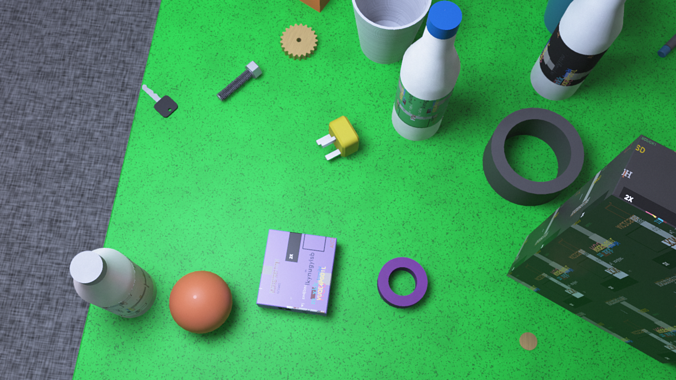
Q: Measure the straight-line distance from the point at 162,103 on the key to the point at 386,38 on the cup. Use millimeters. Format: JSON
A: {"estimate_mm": 283}
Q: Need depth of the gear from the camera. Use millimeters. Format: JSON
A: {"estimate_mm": 858}
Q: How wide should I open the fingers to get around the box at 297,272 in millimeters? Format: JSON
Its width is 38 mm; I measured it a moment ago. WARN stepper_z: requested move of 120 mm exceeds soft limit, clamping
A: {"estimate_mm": 38}
